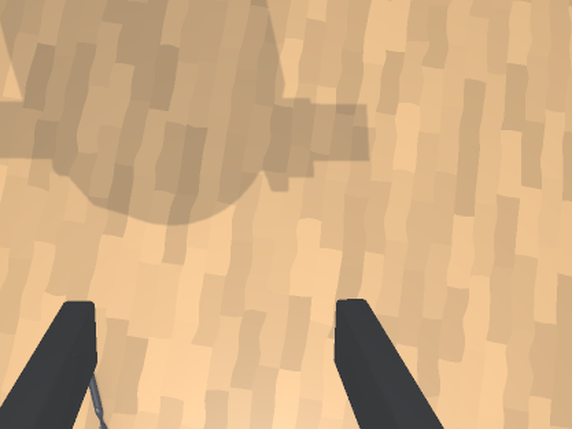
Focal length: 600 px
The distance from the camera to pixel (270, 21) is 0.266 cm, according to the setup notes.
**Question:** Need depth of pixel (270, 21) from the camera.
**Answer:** I think there's been a mix-up: it looks like 0.266 metres, not 0.266 cm.

